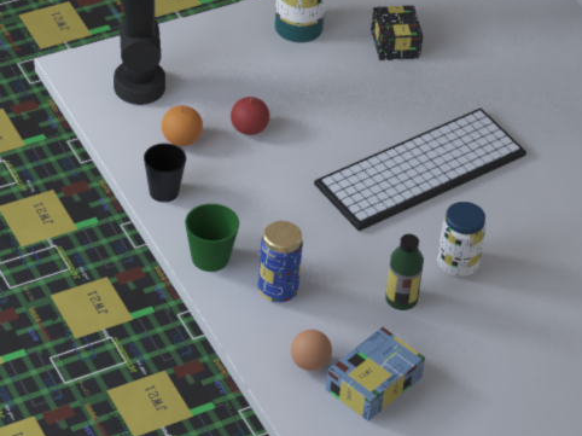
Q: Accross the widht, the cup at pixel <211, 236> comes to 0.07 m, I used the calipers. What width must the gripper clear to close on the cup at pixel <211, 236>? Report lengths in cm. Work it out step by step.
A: Physical size = 7.0 cm (as stated)
So the width is 7.0 cm.
